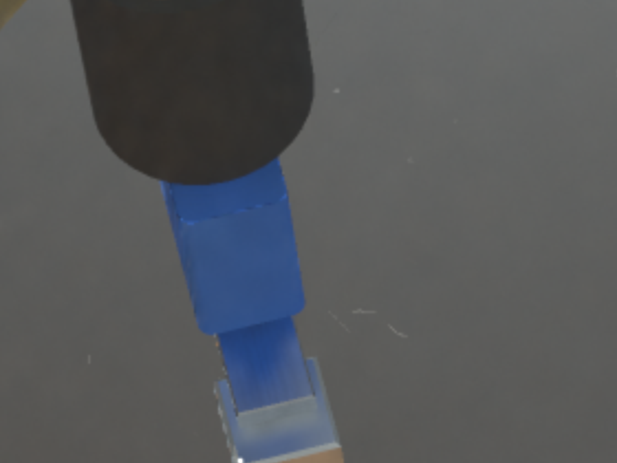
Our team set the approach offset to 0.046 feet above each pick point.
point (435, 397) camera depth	5.5 feet
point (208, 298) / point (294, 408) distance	0.1 feet
